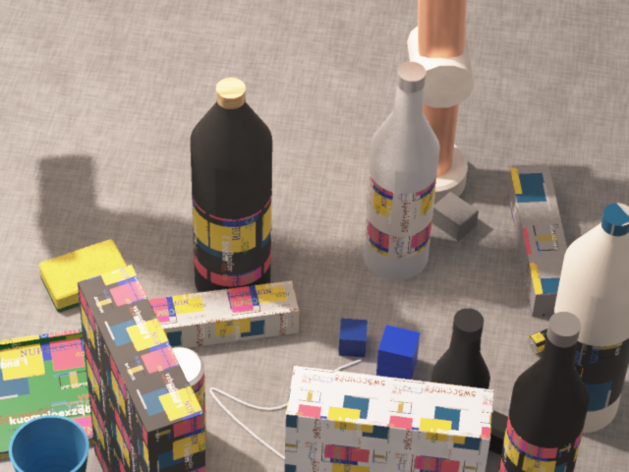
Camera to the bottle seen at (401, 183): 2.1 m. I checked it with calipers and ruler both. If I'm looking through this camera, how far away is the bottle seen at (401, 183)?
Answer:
2.1 m.
